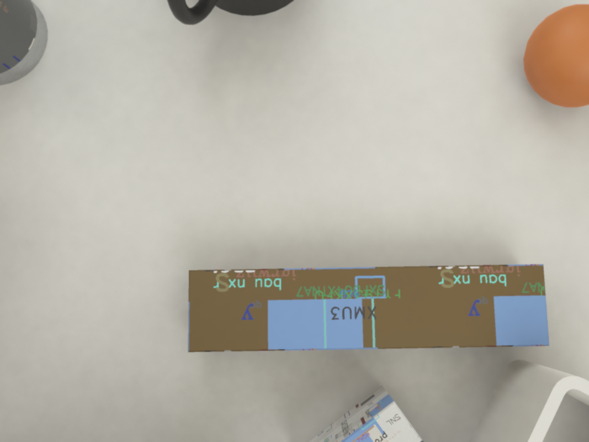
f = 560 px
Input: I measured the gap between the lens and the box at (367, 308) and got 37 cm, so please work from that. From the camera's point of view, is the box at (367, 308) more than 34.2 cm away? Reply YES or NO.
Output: YES
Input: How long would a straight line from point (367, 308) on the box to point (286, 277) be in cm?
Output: I get 5.8 cm.
